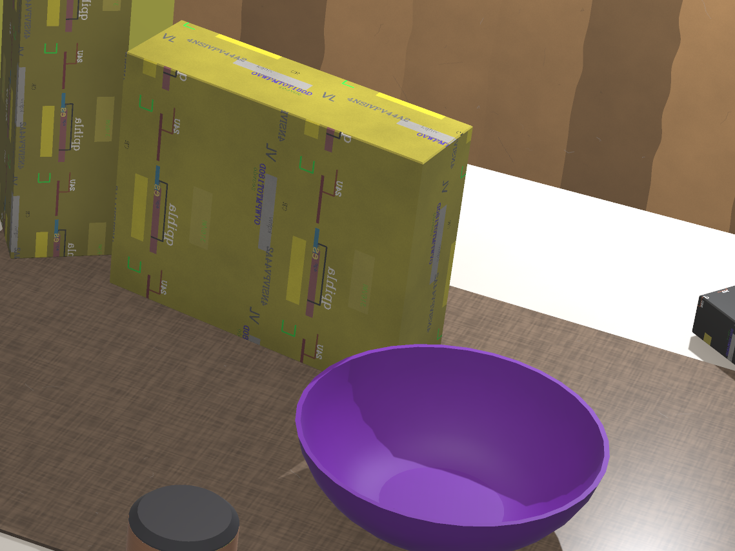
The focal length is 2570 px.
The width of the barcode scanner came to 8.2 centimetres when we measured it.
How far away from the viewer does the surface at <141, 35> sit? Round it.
264 centimetres
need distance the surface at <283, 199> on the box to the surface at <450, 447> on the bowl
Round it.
18 centimetres
